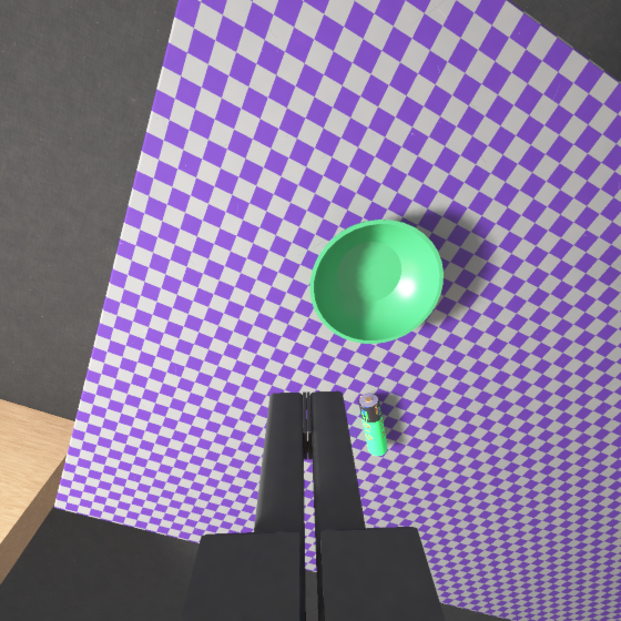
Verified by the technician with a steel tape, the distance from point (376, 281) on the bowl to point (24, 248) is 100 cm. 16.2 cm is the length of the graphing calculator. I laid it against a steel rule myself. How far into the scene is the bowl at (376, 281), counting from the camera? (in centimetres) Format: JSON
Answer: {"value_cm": 26.6}
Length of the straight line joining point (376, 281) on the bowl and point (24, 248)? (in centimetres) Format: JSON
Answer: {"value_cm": 100}
